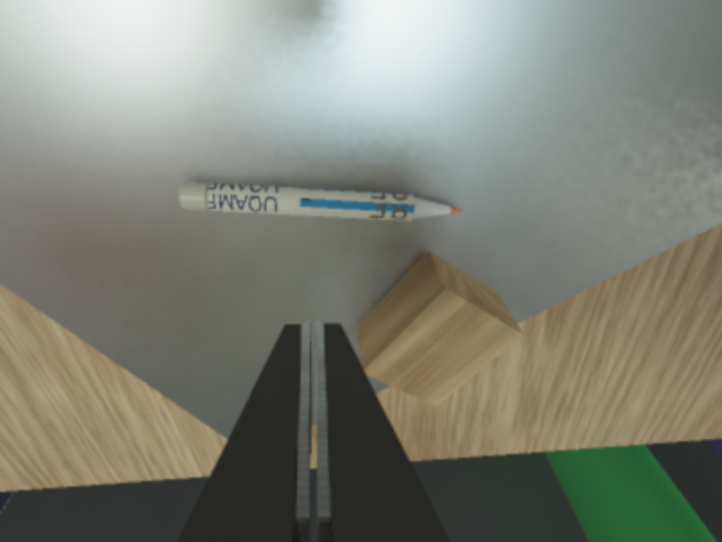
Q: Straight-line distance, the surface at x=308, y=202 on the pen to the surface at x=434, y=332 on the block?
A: Taking depth into account, the surface at x=308, y=202 on the pen and the surface at x=434, y=332 on the block are 0.063 m apart.
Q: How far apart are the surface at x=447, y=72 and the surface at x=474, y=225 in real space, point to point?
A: The straight-line distance between the surface at x=447, y=72 and the surface at x=474, y=225 is 0.054 m.
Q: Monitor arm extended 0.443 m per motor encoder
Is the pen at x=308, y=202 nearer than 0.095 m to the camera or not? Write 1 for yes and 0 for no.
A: 0
